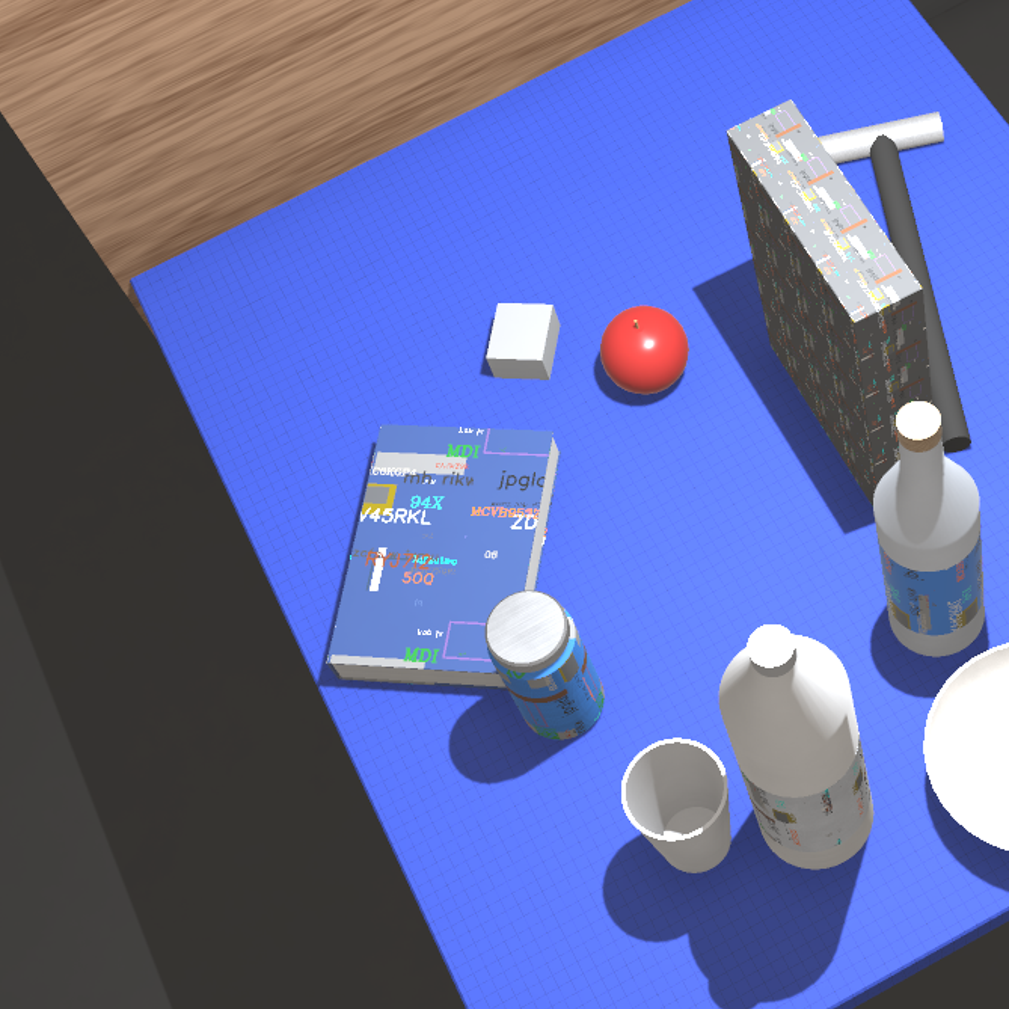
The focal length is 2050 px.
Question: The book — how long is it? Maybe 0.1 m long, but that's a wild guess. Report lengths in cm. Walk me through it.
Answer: Depth ≈ 169.1 cm
Opposite edges: (418, 683), (476, 428)
Size in pixels = √((476 - 418)² + (683 - 428)²) = 262 px
Real size = depth × size in pixels / focal length = 169.1 × 262 / 2050 = 21.6 cm
